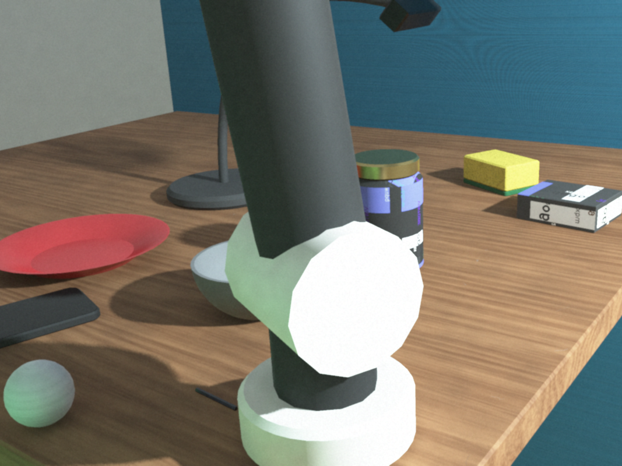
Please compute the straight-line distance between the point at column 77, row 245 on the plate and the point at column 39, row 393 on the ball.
0.37 m

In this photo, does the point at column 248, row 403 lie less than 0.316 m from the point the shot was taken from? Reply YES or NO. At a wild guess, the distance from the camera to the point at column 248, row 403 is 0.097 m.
NO

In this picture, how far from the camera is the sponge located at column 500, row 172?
0.896 m

